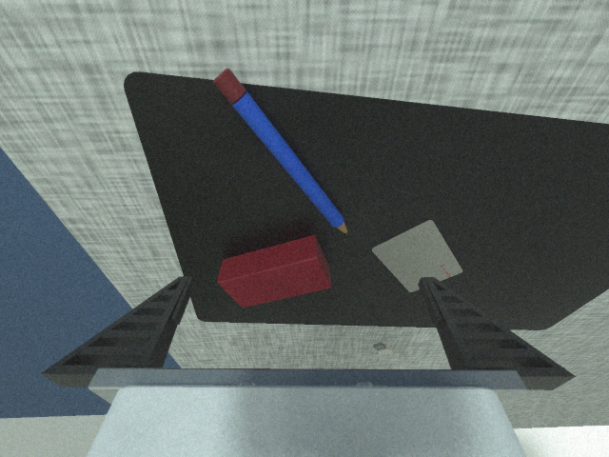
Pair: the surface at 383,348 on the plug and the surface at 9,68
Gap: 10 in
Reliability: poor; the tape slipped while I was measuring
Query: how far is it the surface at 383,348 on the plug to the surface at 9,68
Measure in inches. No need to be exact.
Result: 16
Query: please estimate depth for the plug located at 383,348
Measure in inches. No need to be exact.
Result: 14
